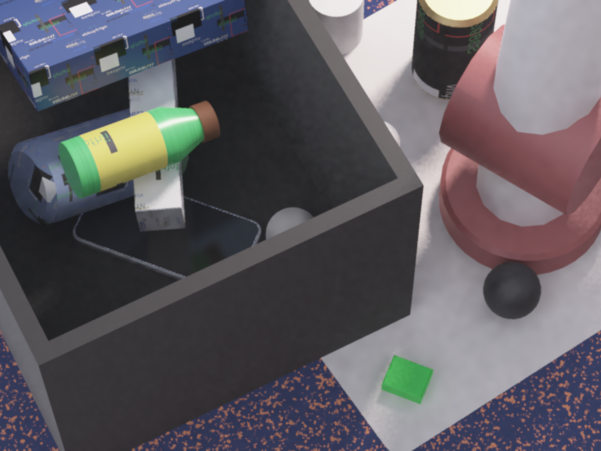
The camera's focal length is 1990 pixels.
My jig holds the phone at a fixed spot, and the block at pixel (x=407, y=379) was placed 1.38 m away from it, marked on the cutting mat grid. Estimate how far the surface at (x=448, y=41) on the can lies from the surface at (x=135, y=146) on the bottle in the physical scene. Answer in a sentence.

A string stretched from the surface at (x=135, y=146) on the bottle to the surface at (x=448, y=41) on the can would measure 0.25 m.

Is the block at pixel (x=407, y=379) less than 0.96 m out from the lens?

no

